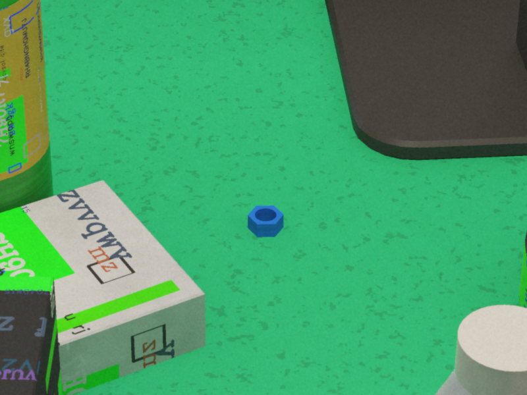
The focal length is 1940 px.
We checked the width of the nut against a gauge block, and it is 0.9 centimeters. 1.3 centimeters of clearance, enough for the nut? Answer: yes
